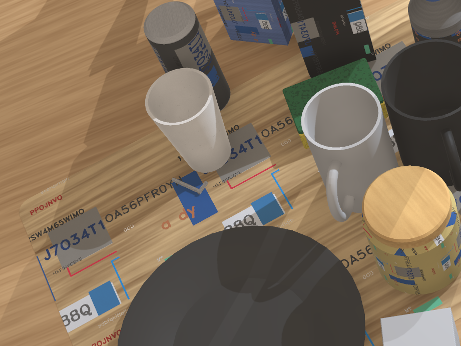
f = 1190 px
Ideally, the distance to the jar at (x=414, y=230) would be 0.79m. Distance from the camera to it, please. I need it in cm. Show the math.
Physical span ~ 12.1 cm
Endpoints: (398, 167), (427, 293)
Apparent span = sqrt((427 - 398)**2 + (293 - 167)**2) = 129 px
Distance from the camera = focal length * physical span / apparent span = 1190 * 12.1 / 129 = 111.6 cm
